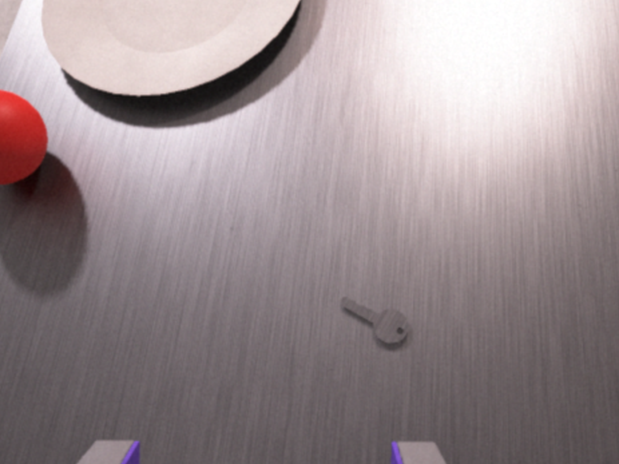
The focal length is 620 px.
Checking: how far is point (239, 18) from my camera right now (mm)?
483 millimetres
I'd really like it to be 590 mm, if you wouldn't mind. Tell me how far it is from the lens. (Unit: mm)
483 millimetres
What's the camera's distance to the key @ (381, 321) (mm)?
371 millimetres
